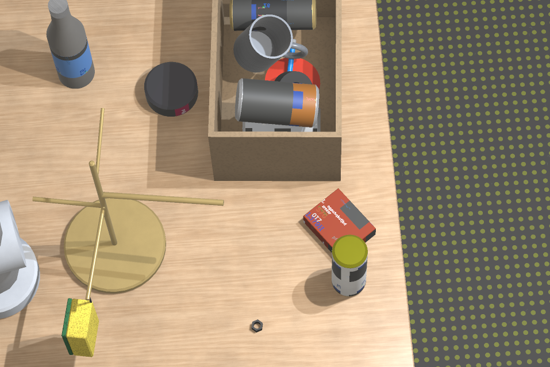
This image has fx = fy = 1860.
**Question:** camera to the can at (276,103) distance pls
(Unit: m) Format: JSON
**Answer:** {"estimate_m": 2.82}

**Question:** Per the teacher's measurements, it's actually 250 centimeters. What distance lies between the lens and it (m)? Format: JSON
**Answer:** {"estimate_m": 2.5}

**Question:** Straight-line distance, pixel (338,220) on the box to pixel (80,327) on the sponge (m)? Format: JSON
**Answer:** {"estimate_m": 0.4}

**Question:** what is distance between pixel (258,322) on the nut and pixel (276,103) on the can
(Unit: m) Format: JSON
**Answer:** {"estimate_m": 0.3}

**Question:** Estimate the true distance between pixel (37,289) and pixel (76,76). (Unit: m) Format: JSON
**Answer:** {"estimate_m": 0.31}

